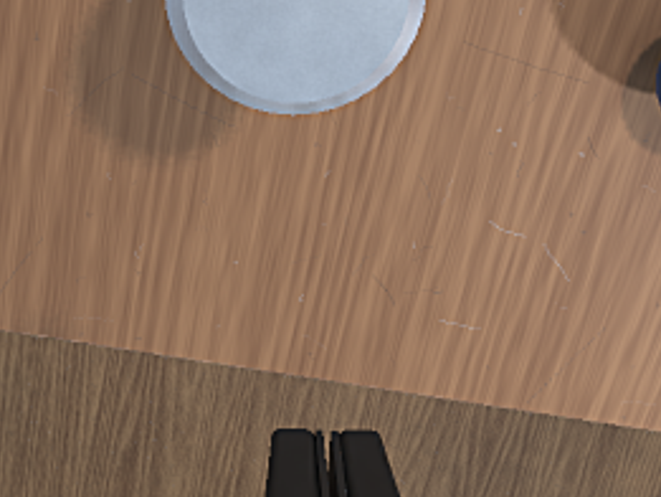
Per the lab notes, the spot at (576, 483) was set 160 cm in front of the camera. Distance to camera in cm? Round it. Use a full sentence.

The camera sees the spot at (576, 483) at a depth of 160 cm.

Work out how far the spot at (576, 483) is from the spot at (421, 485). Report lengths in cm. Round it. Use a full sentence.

In the real scene, the spot at (576, 483) and the spot at (421, 485) are separated by 23 cm, point to point.

